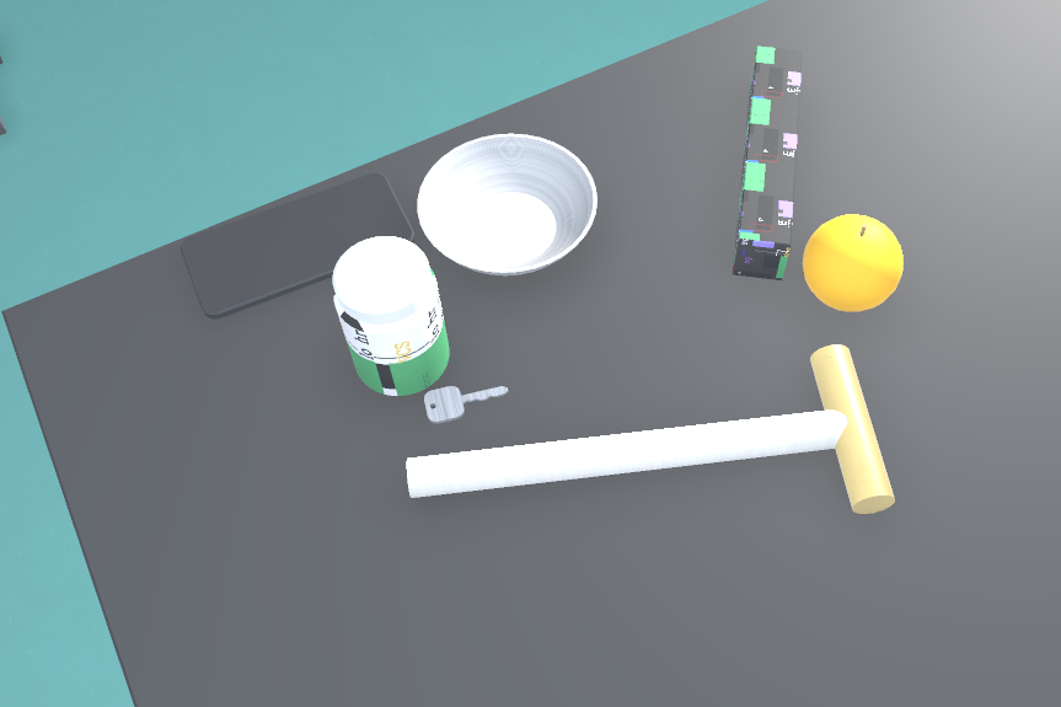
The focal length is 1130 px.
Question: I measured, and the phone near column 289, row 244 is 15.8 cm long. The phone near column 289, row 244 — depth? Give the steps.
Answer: True span = 15.8 cm (given)
Opposite edges: (191, 282), (401, 207)
Span in the image = √((401 − 191)² + (282 − 207)²) = 223 px
Depth = focal length × true span ÷ span in the image = 1130 × 15.8 ÷ 223 = 80.1 cm
